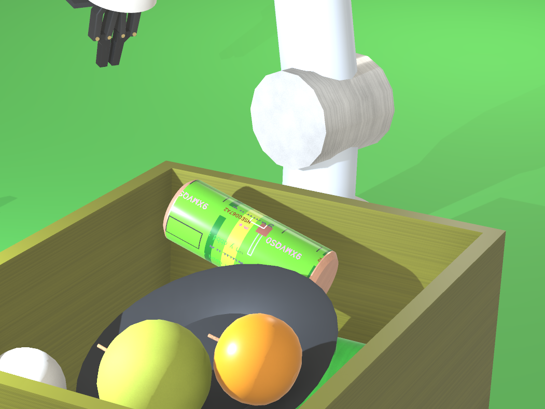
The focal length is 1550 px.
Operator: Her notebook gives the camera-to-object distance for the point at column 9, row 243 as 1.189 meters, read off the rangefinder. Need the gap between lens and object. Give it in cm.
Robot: 118.9
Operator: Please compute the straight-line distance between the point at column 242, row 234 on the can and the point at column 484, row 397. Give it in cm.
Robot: 17.5
